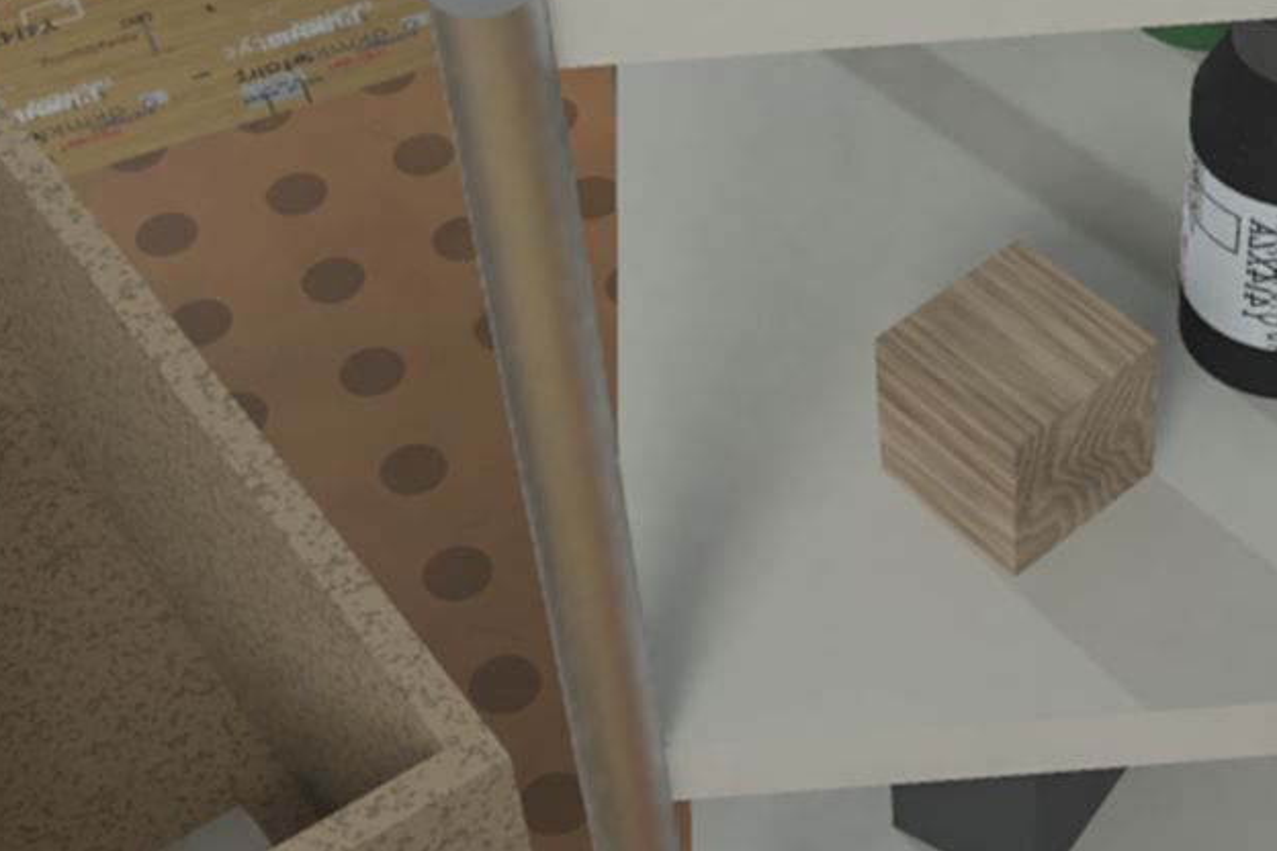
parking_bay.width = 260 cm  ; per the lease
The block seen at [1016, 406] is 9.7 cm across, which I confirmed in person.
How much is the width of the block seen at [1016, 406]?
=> 9.7 cm.
